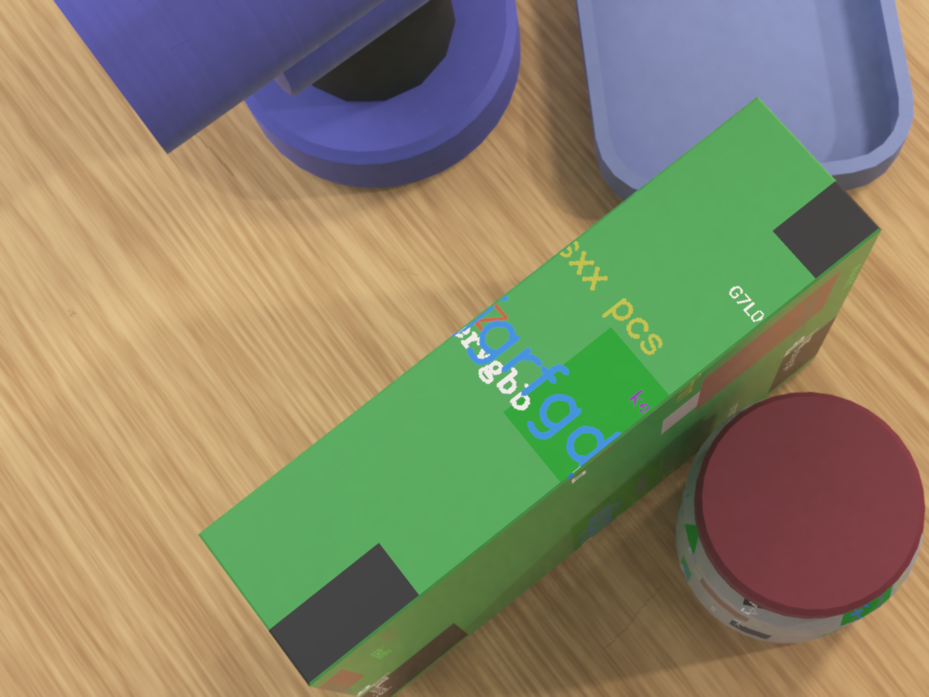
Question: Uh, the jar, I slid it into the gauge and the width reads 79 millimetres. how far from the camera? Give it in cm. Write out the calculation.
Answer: Actual size = 7.9 cm (from the question)
Endpoints: (685, 485), (918, 552)
Size in pixels = √((918 - 685)² + (552 - 485)²) = 242 px
Focal length ≈ 1570 px
Depth = focal length · actual size / size in pixels = 1570 · 7.9 / 242 = 51.3 cm
